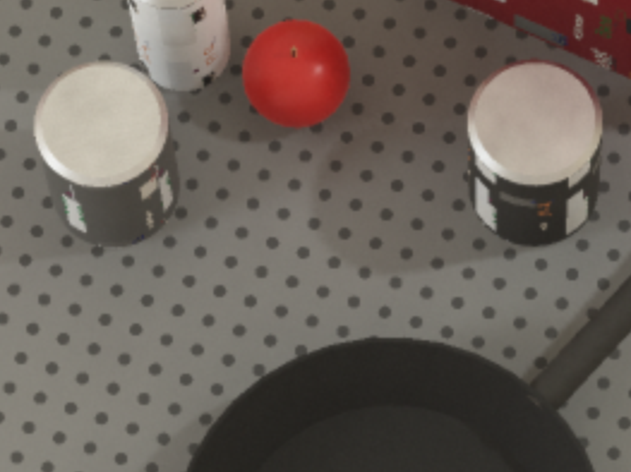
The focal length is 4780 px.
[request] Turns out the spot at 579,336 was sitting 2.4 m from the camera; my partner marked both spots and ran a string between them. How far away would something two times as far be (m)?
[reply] 4.8 m
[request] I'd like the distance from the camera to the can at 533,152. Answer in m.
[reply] Approximately 2.4 m
